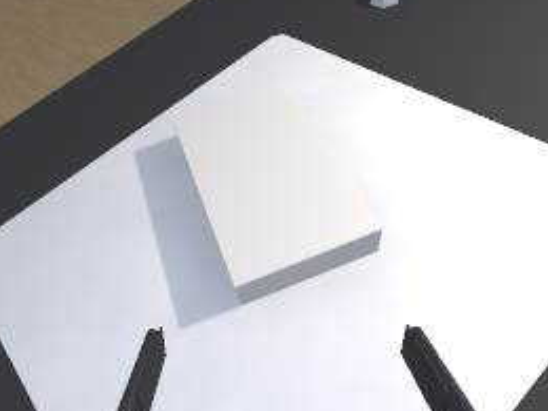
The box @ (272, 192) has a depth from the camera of 12 inches.
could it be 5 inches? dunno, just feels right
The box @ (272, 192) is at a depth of 12 inches.
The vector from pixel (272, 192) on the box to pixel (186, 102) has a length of 8 inches.
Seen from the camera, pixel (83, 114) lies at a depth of 18 inches.
